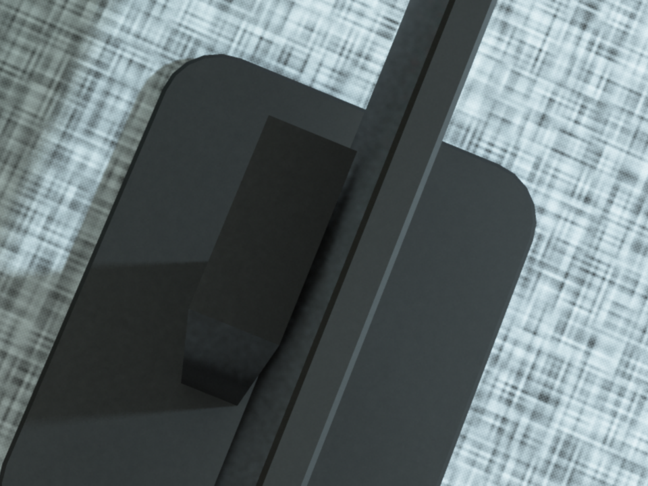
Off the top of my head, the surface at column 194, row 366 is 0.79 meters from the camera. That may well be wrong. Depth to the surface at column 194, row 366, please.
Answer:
About 0.599 meters
